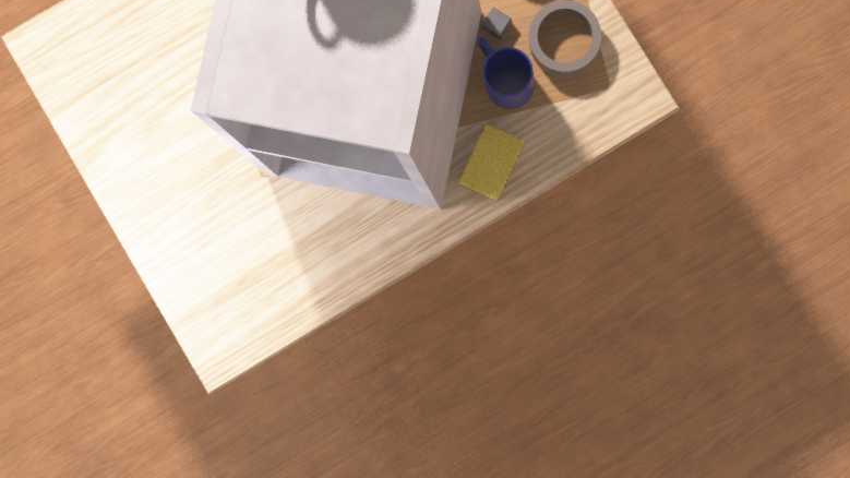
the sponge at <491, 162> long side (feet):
0.3
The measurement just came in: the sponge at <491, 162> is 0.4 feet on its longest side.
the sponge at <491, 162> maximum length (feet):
0.4
